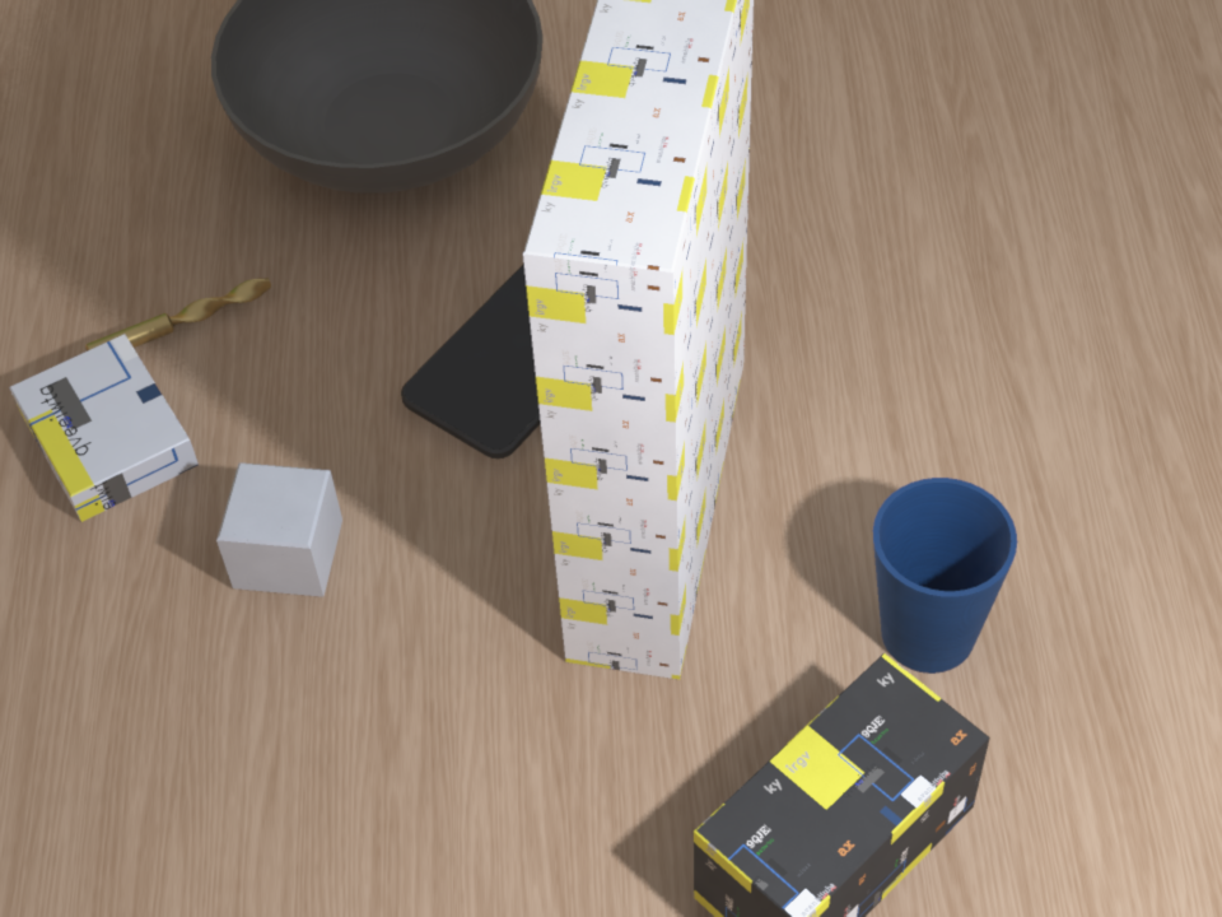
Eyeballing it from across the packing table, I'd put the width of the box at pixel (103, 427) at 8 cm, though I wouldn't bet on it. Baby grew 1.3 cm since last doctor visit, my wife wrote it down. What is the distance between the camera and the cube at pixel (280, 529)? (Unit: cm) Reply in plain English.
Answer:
105.2 cm, roughly.
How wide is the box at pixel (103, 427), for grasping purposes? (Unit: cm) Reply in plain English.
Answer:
Close to 7 cm.
